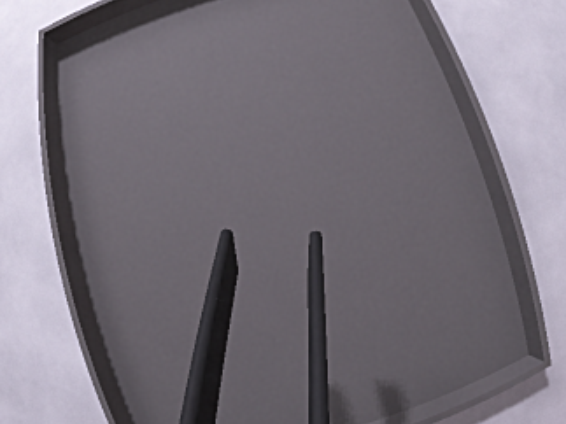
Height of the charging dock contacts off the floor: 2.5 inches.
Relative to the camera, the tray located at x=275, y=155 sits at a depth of 8 inches.
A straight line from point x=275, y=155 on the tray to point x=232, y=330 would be 4 inches long.
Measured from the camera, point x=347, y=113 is 8 inches away.
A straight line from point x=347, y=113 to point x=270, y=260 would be 4 inches long.
